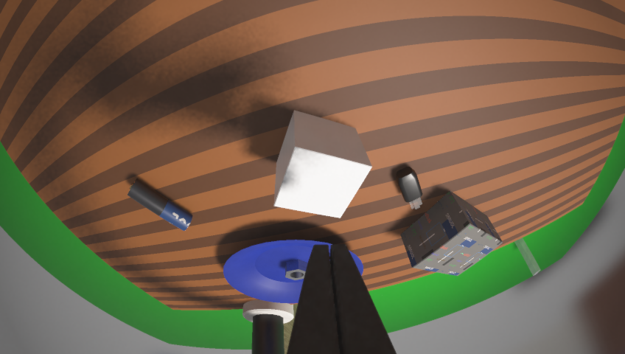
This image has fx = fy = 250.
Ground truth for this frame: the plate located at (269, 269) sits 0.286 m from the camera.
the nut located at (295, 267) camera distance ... 0.265 m
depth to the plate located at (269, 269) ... 0.286 m
